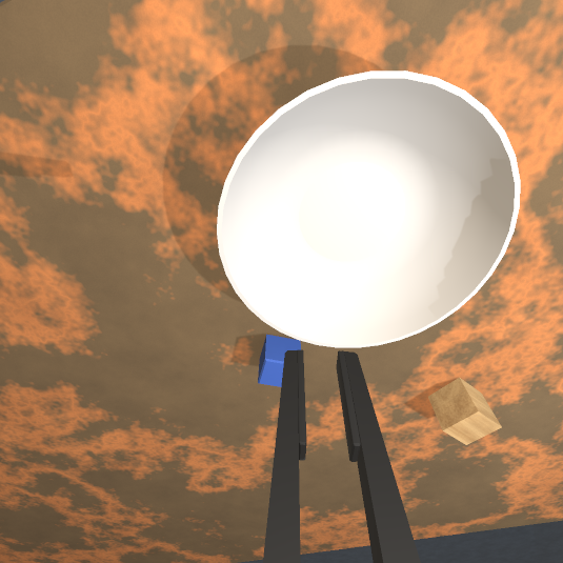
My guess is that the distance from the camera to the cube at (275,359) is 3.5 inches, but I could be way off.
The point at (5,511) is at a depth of 20.2 inches.
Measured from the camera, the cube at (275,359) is 11.1 inches away.
